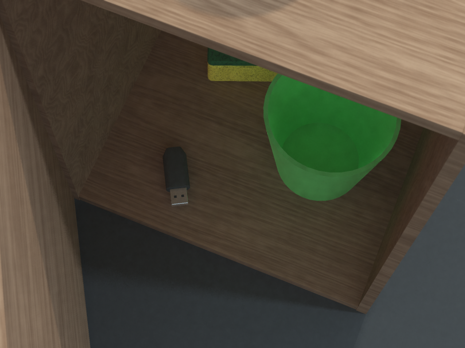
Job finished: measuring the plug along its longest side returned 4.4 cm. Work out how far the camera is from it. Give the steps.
Physical size ~ 4.4 cm (as stated)
Opposite edges: (173, 147), (179, 205)
Size in pixels = sqrt((179 - 173)**2 + (205 - 147)**2) = 58 px
Focal length ~ 960 px
Distance from the camera = focal length * physical size / size in pixels = 960 * 4.4 / 58 = 72.8 cm
